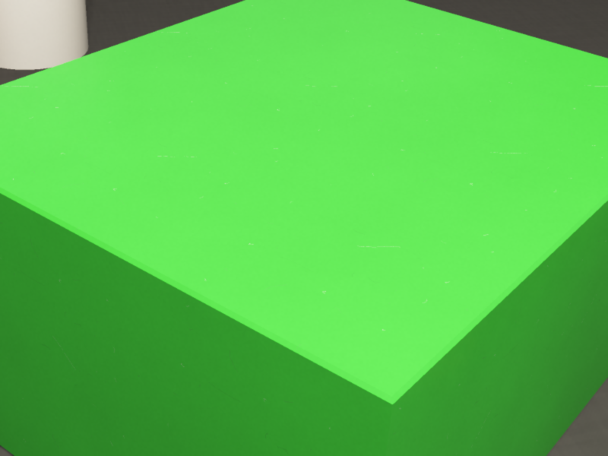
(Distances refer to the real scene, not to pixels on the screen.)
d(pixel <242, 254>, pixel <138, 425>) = 5cm
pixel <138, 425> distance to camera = 21.6cm
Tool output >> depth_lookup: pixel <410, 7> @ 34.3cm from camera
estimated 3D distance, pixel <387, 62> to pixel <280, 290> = 12.7cm
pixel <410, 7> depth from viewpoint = 34.3cm
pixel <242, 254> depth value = 20.2cm
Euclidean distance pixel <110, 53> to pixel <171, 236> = 10.5cm
